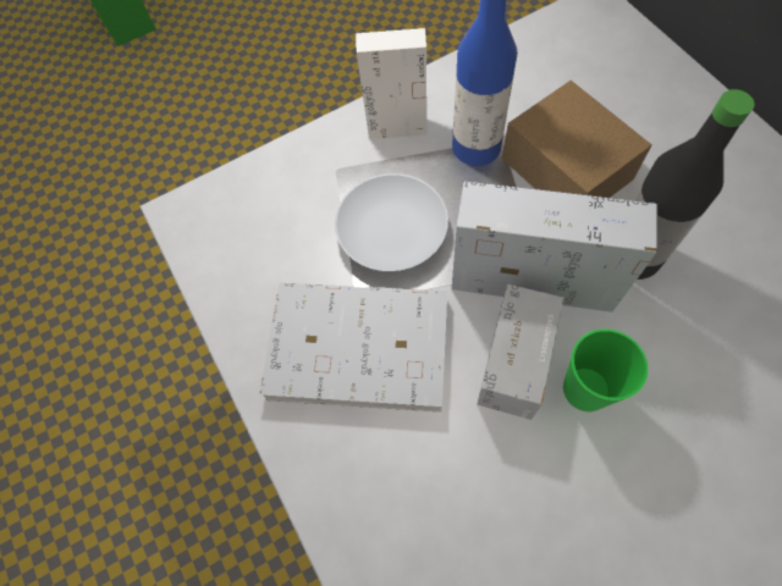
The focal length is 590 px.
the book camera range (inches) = 29.8
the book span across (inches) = 6.2
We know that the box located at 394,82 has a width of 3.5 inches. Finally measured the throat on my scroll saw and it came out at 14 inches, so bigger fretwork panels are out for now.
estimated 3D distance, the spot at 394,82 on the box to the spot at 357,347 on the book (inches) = 14.7
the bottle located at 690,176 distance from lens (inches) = 24.1
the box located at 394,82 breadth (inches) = 3.5
